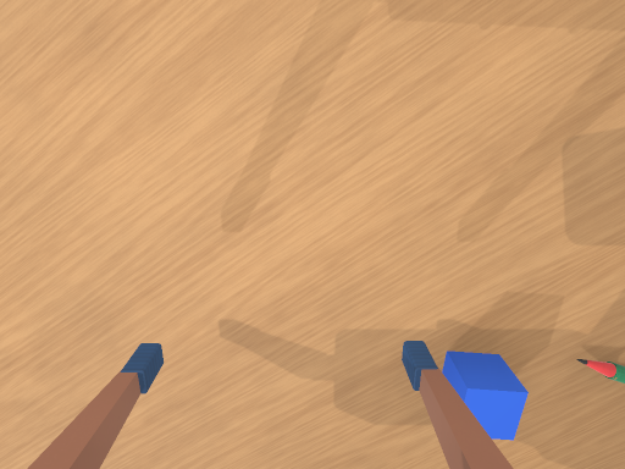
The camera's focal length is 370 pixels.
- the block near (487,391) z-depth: 179 mm
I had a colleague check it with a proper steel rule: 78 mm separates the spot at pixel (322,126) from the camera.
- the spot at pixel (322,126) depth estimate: 78 mm
